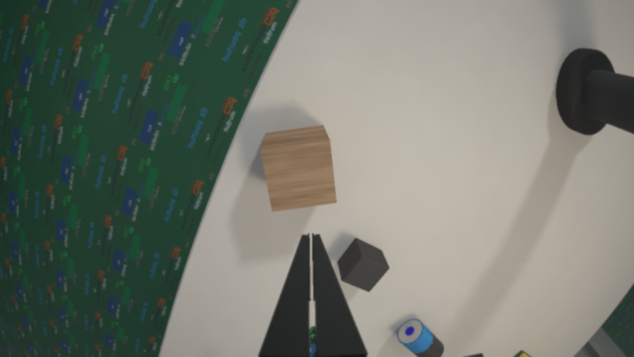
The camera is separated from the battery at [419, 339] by 0.313 m.
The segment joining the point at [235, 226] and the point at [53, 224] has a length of 1.211 m.
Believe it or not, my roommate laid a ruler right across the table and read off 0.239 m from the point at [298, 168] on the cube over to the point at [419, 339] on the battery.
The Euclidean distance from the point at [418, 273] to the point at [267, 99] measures 0.224 m.
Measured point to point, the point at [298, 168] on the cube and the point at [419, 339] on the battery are 0.239 m apart.
